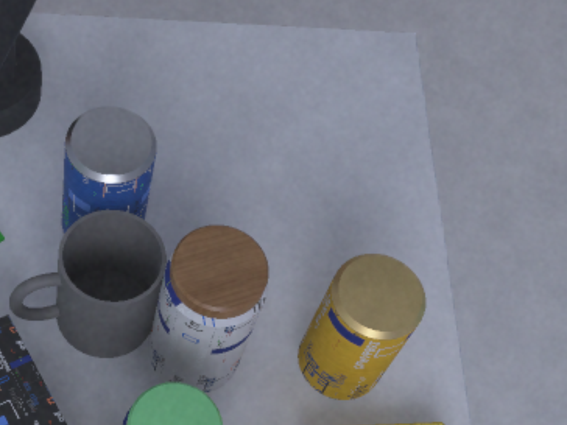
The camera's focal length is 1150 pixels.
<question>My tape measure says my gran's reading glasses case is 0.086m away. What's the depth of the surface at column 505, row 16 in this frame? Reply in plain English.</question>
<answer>1.99m.</answer>
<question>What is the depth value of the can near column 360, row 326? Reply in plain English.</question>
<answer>0.784m or so.</answer>
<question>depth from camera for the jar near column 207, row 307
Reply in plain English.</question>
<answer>Somewhere near 0.741m.</answer>
